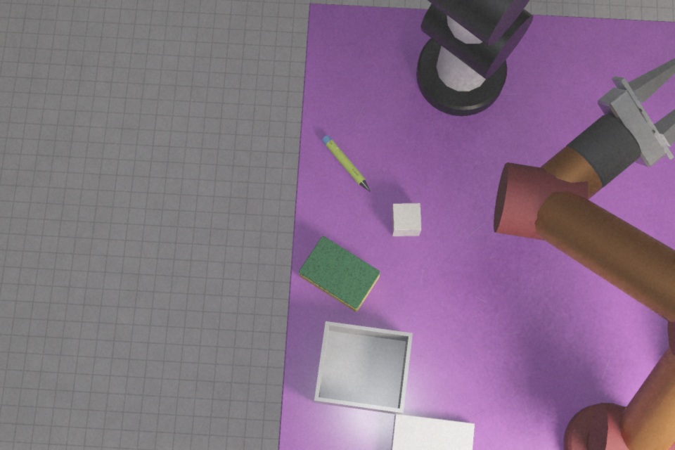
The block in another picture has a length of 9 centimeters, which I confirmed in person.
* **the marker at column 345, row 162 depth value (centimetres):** 143
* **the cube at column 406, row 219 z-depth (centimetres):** 138
